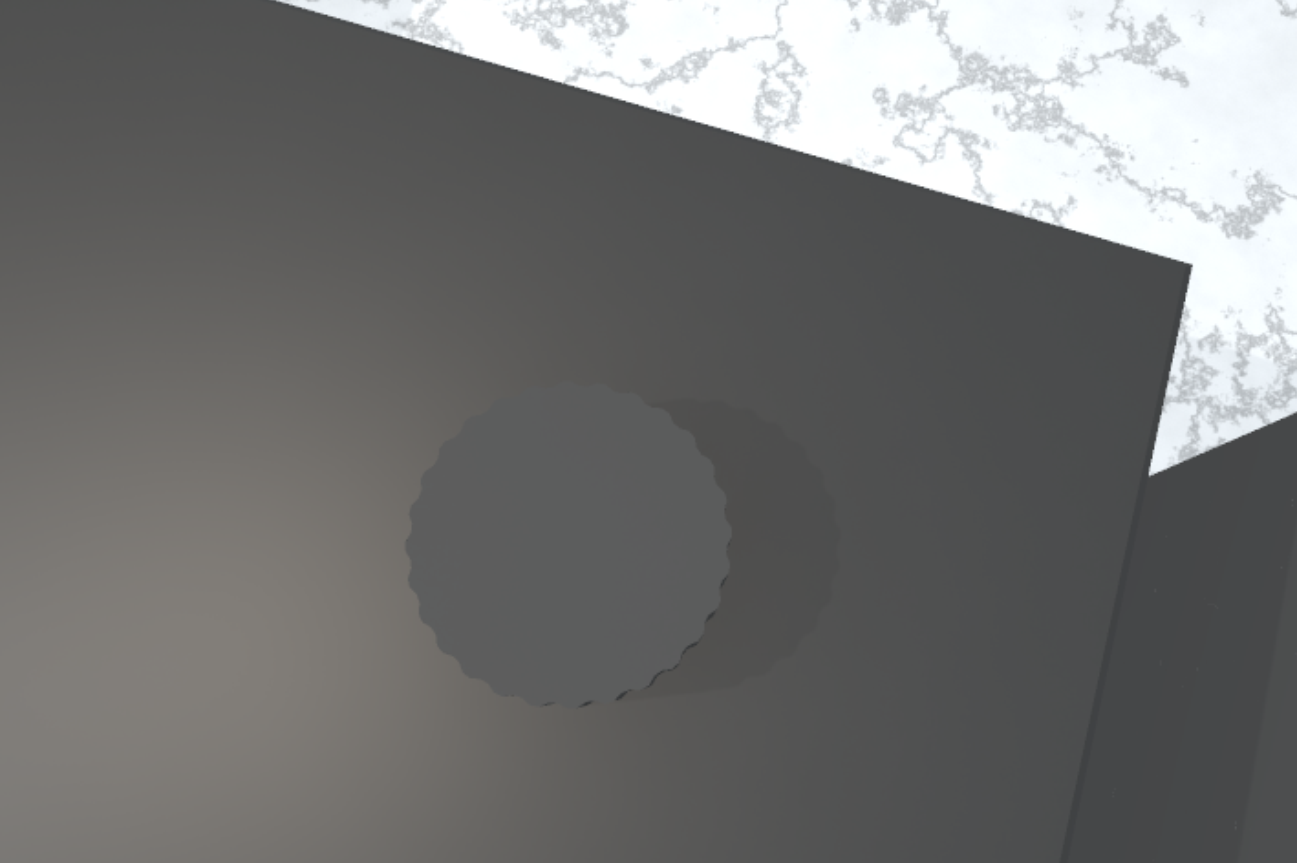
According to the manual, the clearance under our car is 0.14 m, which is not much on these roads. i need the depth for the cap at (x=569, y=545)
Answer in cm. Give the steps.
True size ≈ 5.3 cm
Opposite edges: (409, 536), (725, 554)
Size in the image = √((725 - 409)² + (554 - 536)²) = 317 px
Focal length ≈ 1170 px
Distance = focal length × true size / size in the image = 1170 × 5.3 / 317 = 19.6 cm
